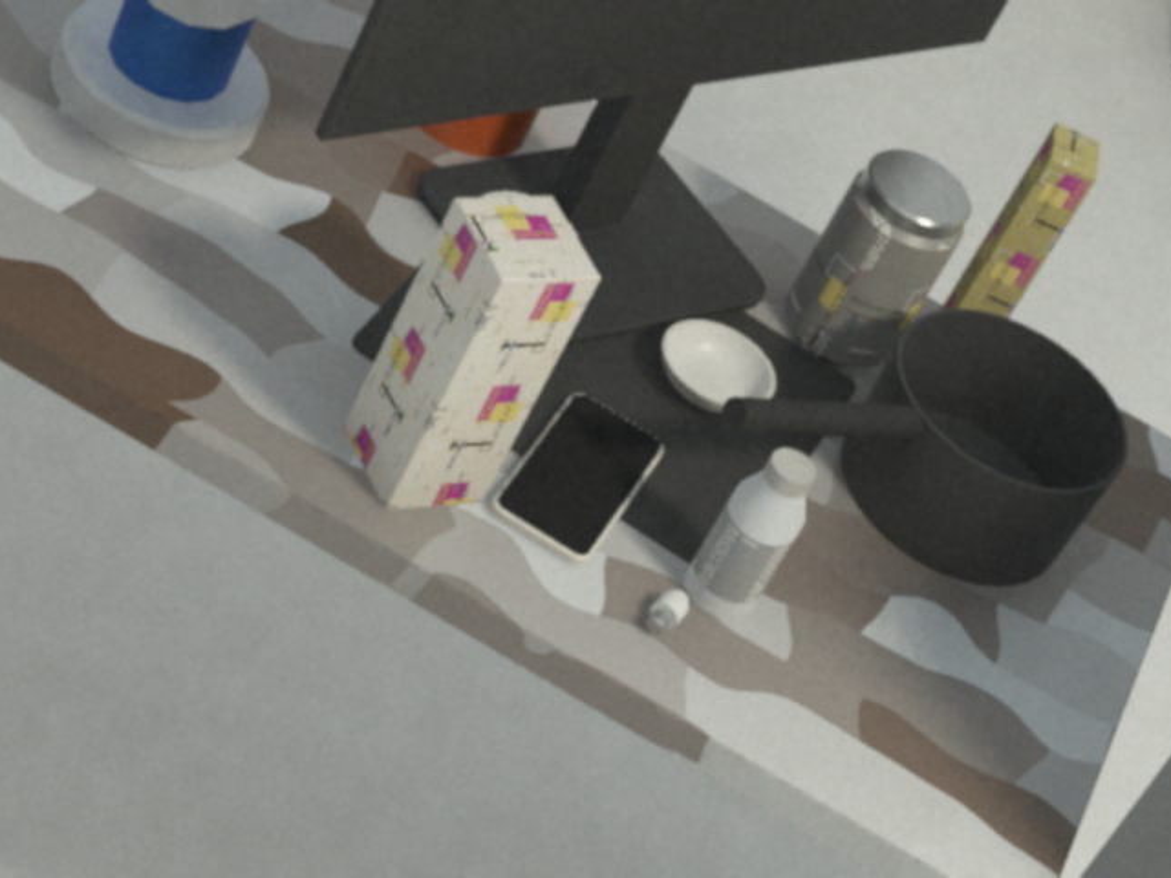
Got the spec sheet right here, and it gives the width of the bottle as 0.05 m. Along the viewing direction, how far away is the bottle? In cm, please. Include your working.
Physical span ≈ 5.0 cm (from the question)
Edges: (721, 513), (785, 551)
Apparent span = √((785 − 721)² + (551 − 513)²) = 74 px
Focal length ≈ 3750 px
Distance from the camera = focal length × physical span ÷ apparent span = 3750 × 5.0 ÷ 74 = 253.4 cm
